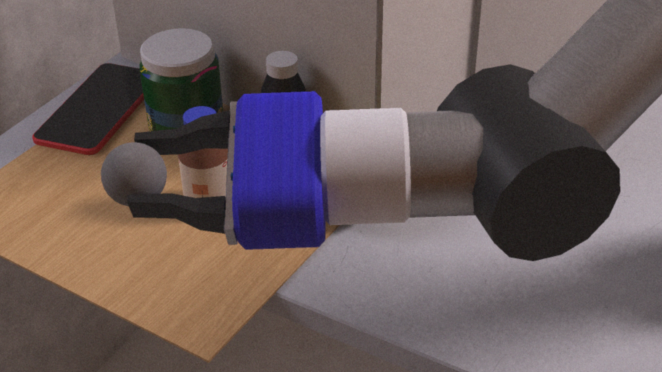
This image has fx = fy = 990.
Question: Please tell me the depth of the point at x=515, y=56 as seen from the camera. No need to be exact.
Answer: 107 centimeters

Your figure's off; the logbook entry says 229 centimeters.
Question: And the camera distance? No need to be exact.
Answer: 229 centimeters

